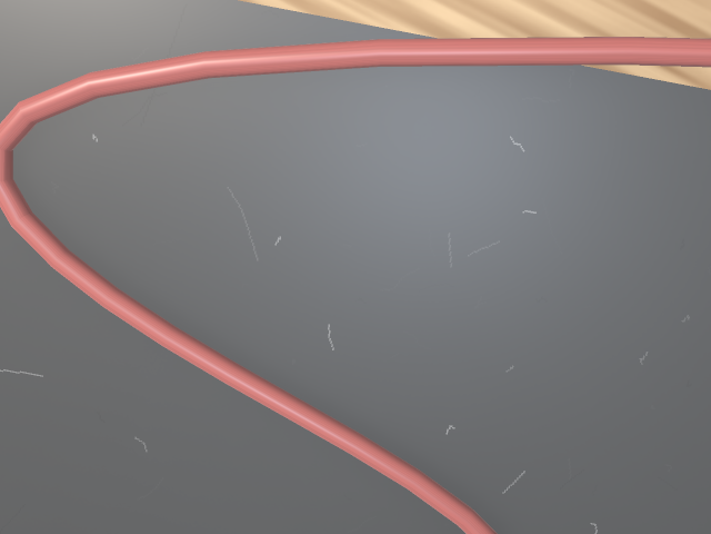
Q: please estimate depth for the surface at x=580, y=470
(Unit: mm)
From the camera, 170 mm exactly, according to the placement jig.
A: 170 mm
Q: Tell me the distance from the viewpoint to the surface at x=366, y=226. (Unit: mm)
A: approx. 159 mm
